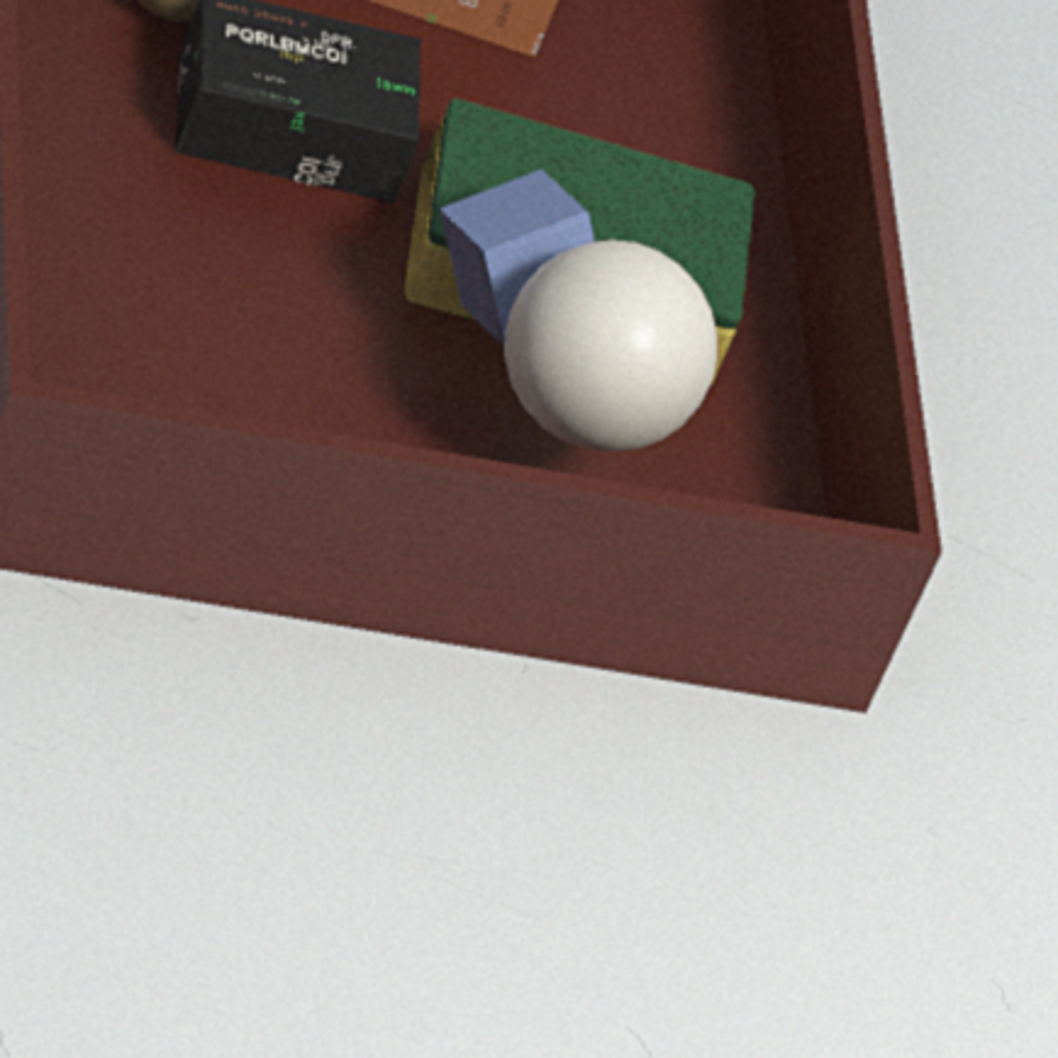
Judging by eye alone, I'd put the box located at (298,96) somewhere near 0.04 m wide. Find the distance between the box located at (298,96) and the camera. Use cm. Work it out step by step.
Actual size ≈ 5.7 cm
Endpoints: (280, 177), (318, 15)
Size in the image = √((318 − 280)² + (177 − 15)²) = 166 px
Focal length ≈ 9460 px
Depth = focal length × actual size / size in the image = 9460 × 5.7 / 166 = 324.8 cm
